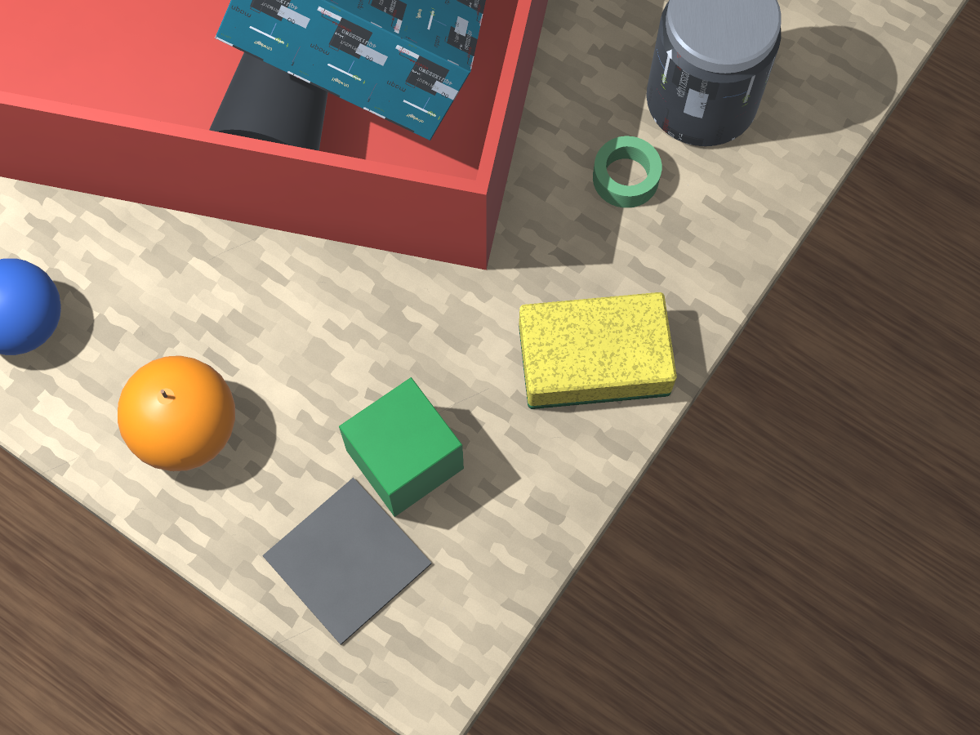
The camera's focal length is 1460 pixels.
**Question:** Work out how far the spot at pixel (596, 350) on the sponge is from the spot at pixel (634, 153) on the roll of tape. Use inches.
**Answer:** 6.7 inches

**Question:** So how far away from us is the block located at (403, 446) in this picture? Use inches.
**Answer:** 37.2 inches

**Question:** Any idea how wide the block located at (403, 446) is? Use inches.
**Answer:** 2.5 inches

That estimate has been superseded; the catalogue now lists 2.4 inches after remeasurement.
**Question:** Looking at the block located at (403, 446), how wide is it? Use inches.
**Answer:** 2.4 inches

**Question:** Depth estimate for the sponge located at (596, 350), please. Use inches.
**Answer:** 37.7 inches

